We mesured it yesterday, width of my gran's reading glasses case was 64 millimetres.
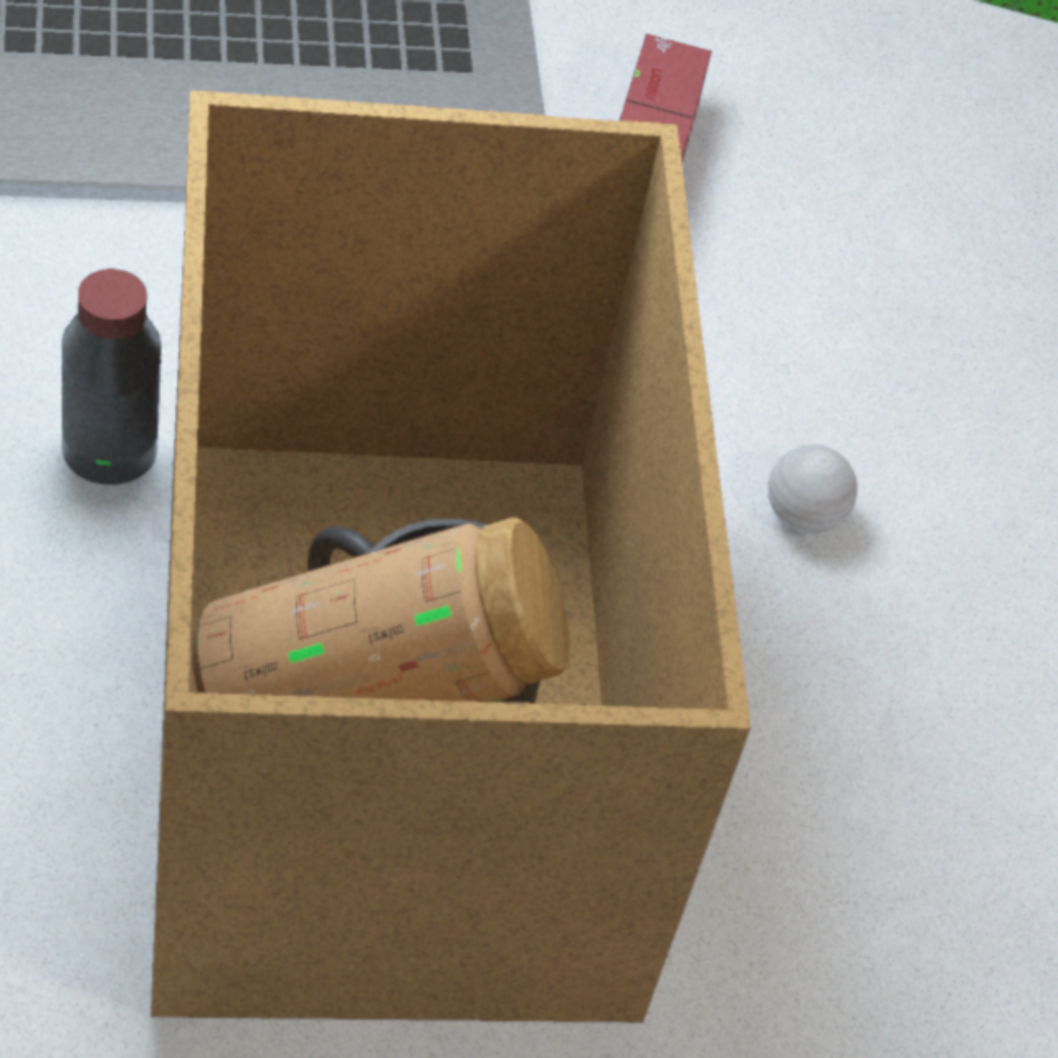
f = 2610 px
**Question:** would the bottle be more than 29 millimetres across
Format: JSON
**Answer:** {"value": true}

